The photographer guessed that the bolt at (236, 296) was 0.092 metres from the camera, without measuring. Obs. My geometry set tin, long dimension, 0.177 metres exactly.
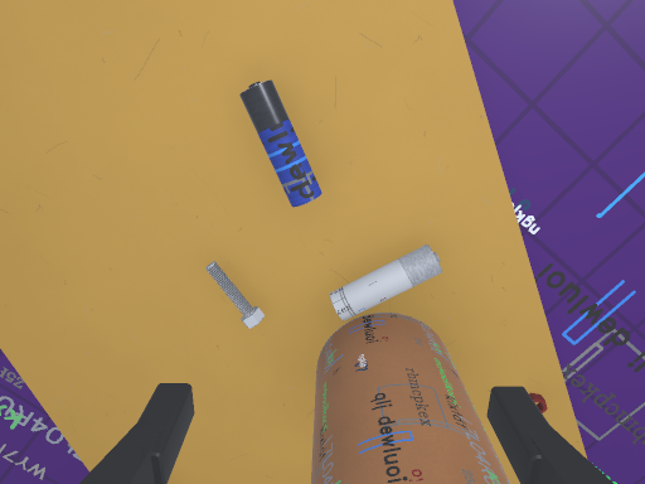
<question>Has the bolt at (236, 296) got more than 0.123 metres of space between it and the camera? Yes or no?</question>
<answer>Yes</answer>
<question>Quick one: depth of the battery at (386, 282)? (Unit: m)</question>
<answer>0.193 metres</answer>
